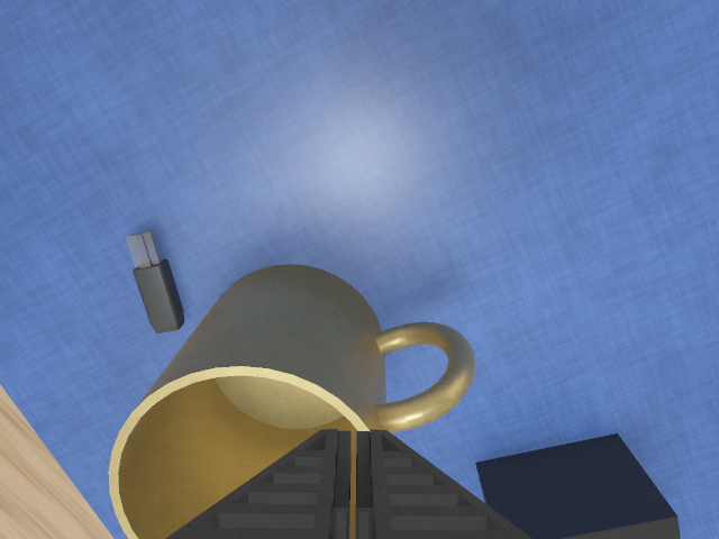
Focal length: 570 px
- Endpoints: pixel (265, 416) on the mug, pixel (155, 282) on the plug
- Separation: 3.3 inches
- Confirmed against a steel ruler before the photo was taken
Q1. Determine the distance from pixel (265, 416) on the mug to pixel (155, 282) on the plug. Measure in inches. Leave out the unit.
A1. 3.3

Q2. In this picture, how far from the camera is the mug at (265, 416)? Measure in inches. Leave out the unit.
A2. 11

